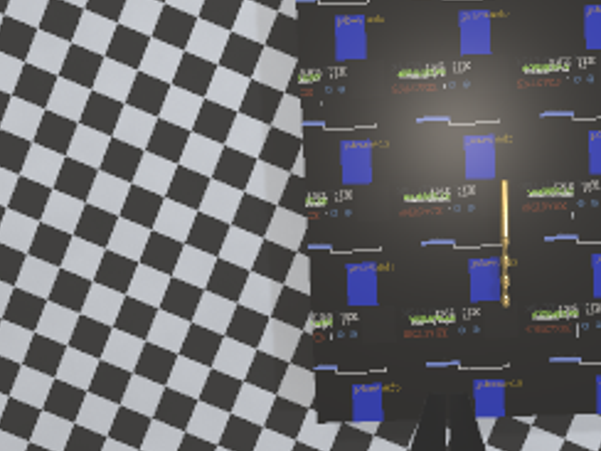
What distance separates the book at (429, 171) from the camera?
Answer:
~9.5 in
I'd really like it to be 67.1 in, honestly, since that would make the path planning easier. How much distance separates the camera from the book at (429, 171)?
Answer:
~9.5 in
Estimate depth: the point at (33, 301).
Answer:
~12 in
